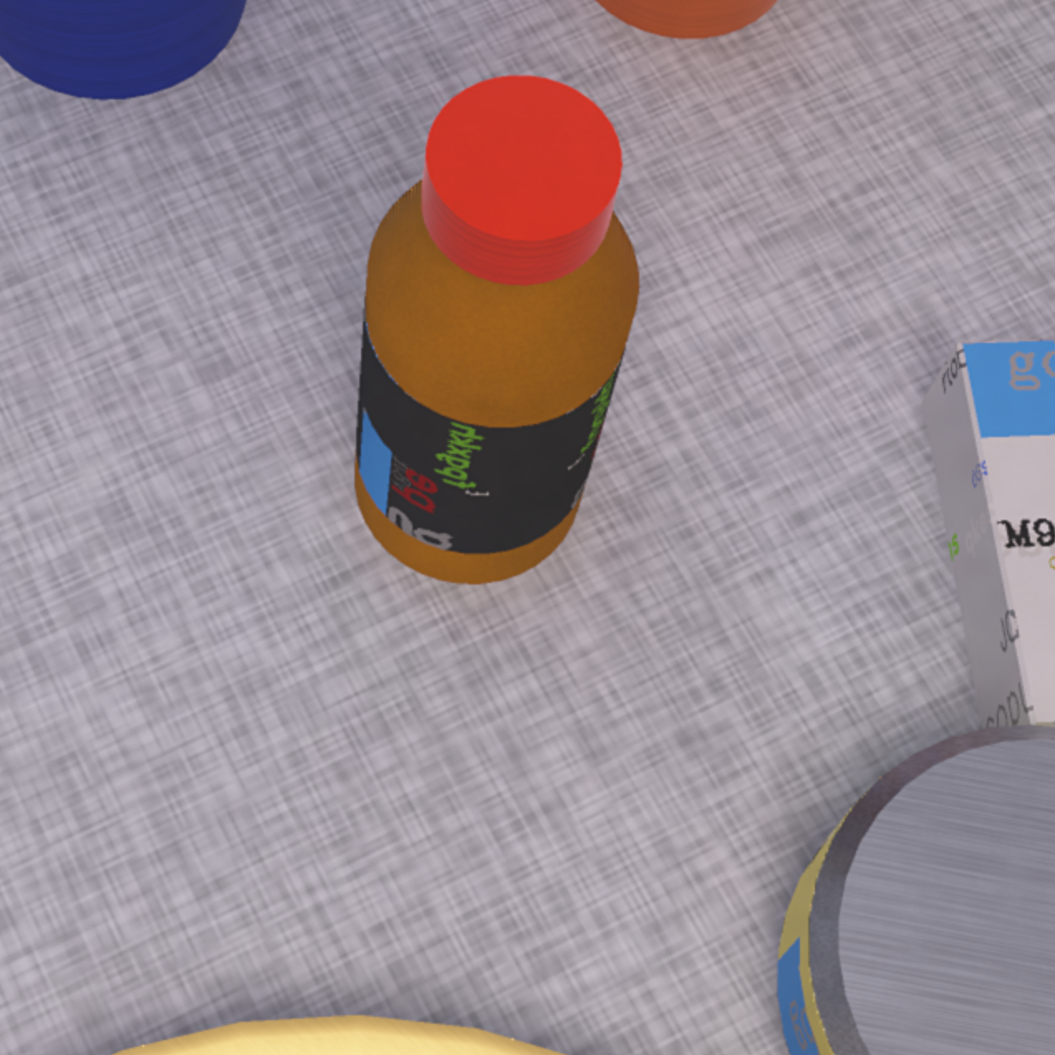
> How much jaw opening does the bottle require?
4.4 centimetres
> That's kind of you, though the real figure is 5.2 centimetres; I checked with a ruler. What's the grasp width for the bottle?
5.2 centimetres
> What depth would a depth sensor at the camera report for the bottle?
41.2 centimetres
